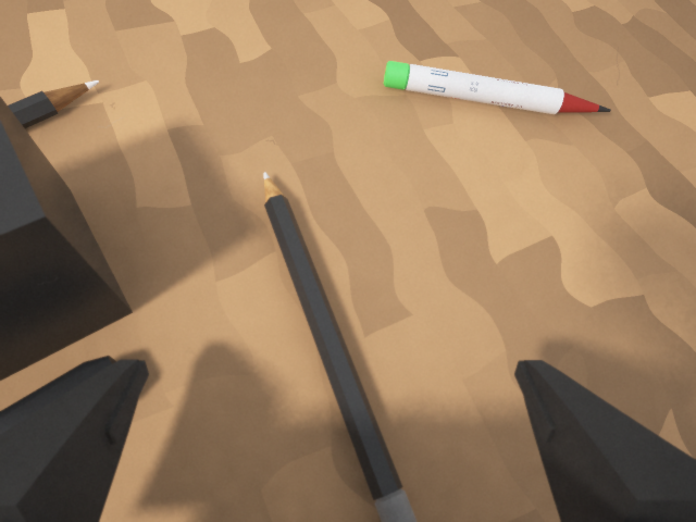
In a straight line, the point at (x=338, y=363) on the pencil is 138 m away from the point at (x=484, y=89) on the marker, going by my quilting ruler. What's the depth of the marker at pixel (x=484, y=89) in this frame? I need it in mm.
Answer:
The depth is 198 mm.
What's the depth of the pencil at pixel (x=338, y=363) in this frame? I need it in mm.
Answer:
Looks like 136 mm.
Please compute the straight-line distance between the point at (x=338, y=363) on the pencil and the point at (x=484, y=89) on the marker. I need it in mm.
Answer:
I think there's been a mix-up: it looks like 138 mm, not 138 m.
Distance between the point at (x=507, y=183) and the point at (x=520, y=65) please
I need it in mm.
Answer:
The distance is about 76 mm.
